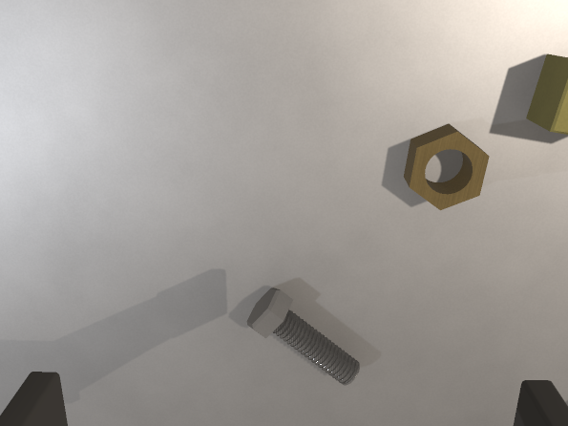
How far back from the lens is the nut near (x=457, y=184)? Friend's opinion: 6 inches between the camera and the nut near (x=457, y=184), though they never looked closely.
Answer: ~8.1 inches
